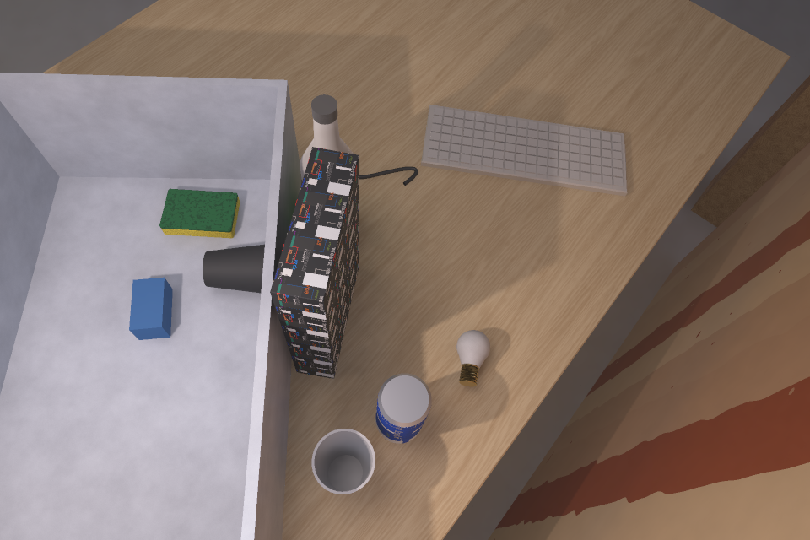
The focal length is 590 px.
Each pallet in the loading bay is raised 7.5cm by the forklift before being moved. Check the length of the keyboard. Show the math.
Depth ≈ 102.7 cm
Edge pixels: (425, 135), (625, 165)
Span in pixels = √((625 − 425)² + (165 − 135)²) = 202 px
Actual span = depth × span in pixels / focal length = 102.7 × 202 / 590 = 35.2 cm
